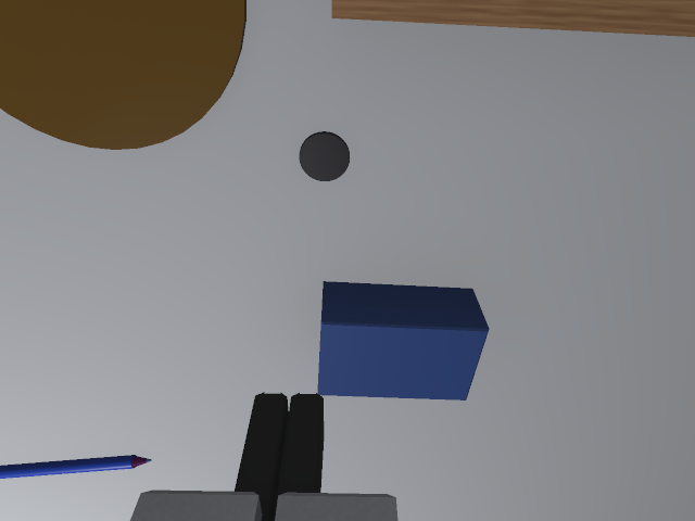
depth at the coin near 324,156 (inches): 6.5
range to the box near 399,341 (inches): 7.1
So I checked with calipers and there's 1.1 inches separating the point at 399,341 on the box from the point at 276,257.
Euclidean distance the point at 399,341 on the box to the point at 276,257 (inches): 1.1
